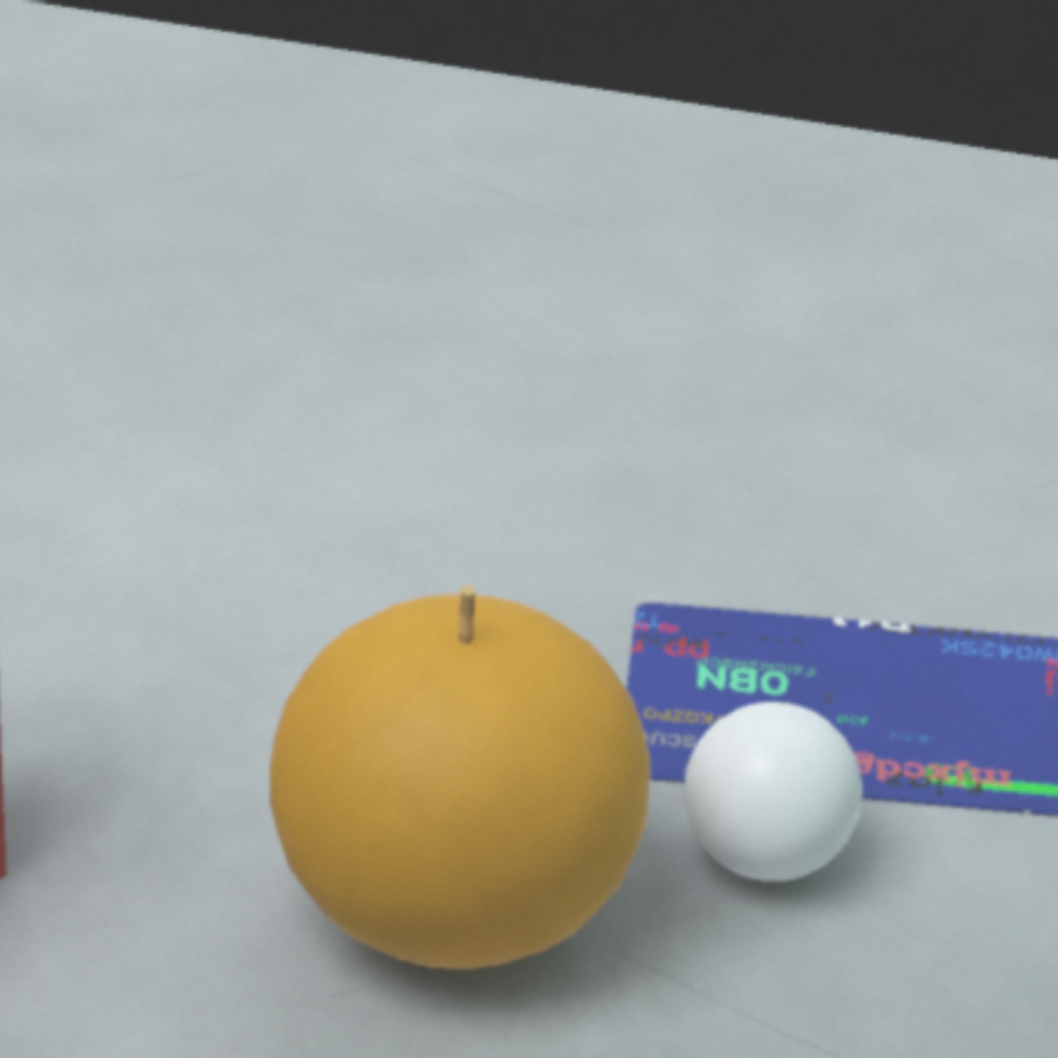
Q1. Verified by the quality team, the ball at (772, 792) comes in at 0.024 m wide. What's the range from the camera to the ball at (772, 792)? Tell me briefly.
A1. 0.549 m from the camera.

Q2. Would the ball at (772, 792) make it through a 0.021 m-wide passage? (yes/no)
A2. no

